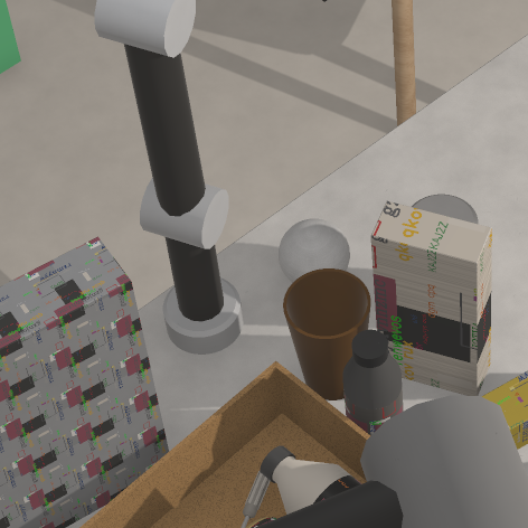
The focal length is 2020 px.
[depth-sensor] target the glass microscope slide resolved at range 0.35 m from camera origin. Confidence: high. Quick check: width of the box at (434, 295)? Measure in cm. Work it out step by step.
Distance from the camera ≈ 173.8 cm
Opposite edges: (375, 298), (490, 299)
Size in the image = √((490 - 375)² + (299 - 298)²) = 115 px
True size = distance from the camera · size in the image / focal length = 173.8 · 115 / 2020 = 9.9 cm
